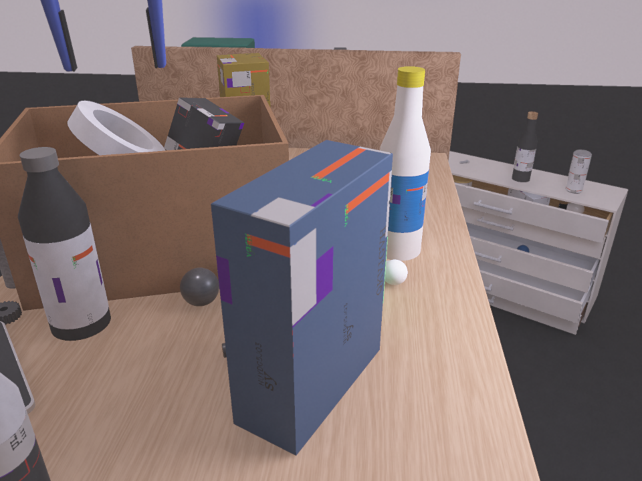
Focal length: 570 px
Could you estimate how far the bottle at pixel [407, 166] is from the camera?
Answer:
The distance between the lens and the bottle at pixel [407, 166] is 65.3 cm.
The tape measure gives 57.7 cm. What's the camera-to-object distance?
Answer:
The range from the camera to the bottle at pixel [407, 166] is 57.7 cm.
